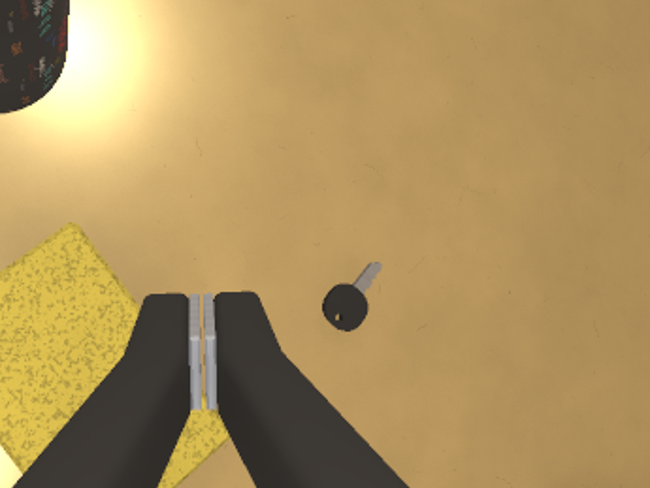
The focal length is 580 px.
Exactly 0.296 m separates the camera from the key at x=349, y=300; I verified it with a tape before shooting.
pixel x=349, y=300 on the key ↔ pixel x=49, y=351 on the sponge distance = 0.146 m
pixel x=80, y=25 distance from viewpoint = 0.244 m
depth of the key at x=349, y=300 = 0.296 m
